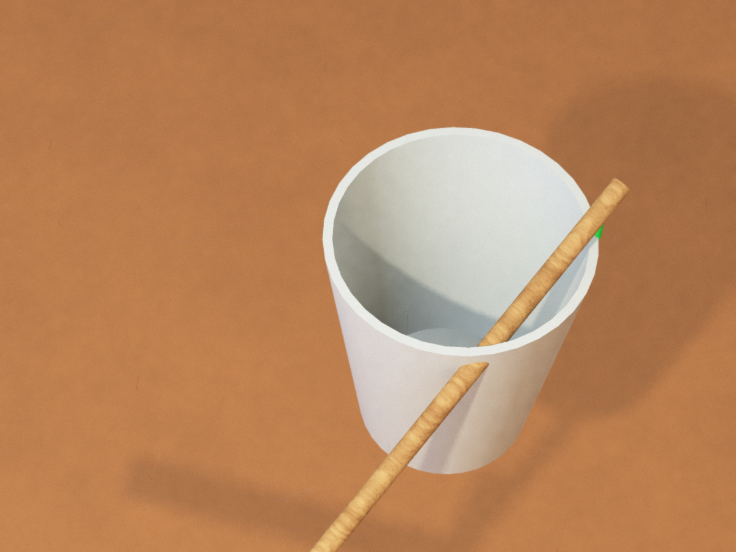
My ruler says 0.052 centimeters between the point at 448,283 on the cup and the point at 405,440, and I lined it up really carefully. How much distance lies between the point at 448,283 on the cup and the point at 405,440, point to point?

About 11.1 centimeters, going by the photo. Is 0.052 centimeters a typo?

